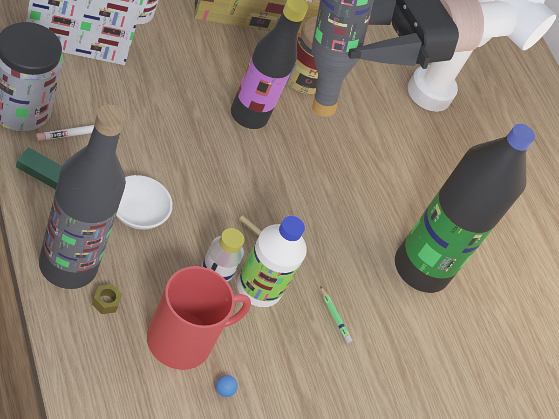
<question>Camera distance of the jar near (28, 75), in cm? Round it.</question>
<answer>142 centimetres.</answer>
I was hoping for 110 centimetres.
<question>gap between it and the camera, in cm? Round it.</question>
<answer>142 centimetres.</answer>
